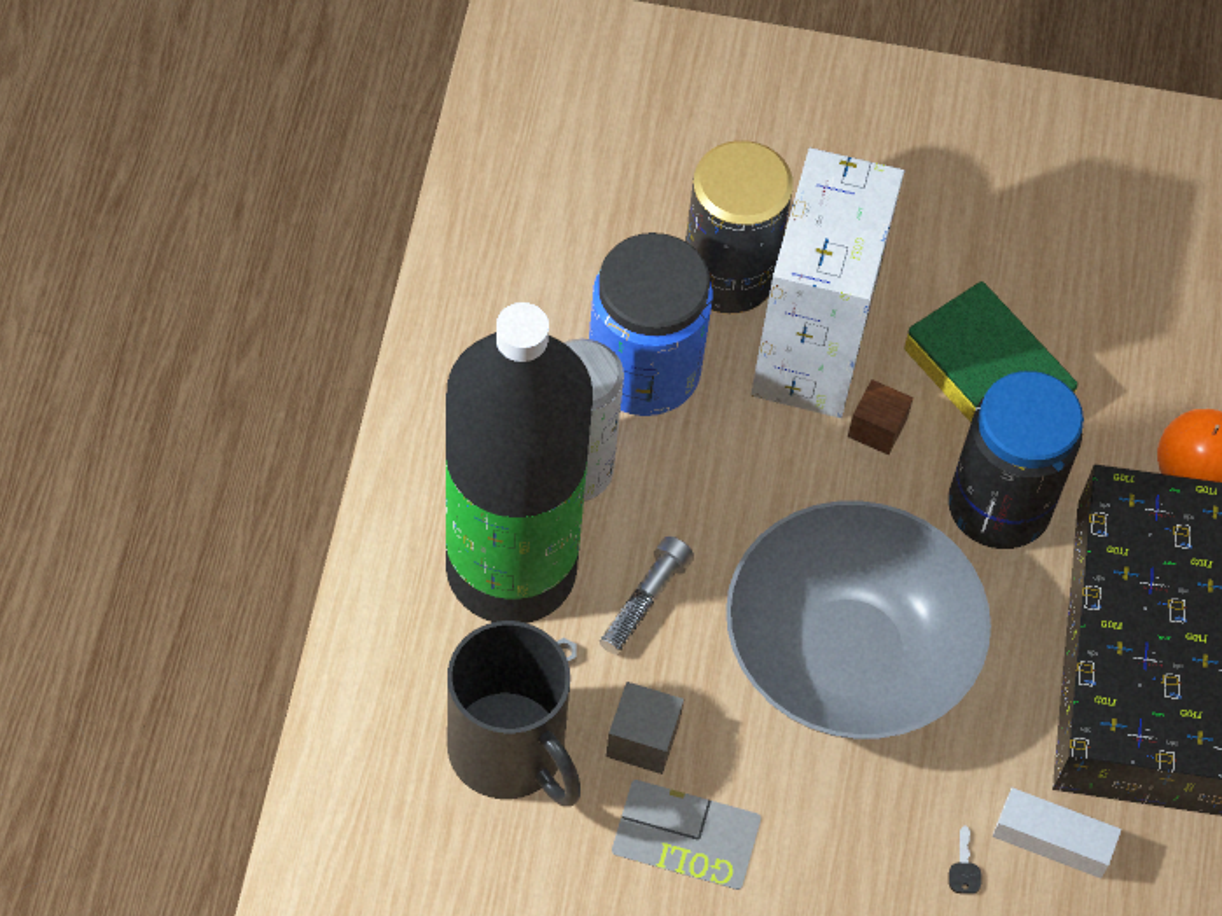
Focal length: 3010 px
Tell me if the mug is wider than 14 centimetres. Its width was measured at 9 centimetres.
no
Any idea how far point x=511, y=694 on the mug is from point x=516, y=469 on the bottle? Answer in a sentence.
It comes to 27 centimetres.
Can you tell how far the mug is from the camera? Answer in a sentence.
It's 242 centimetres away.
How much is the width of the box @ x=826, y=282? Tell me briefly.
8 centimetres
